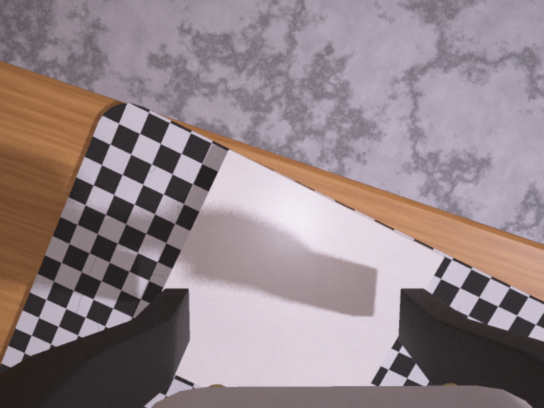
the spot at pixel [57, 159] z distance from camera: 0.143 m
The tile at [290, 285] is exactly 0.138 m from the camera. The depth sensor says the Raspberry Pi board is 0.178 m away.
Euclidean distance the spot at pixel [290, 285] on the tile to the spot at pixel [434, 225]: 0.06 m
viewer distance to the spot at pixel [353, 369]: 0.142 m
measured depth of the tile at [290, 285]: 0.138 m
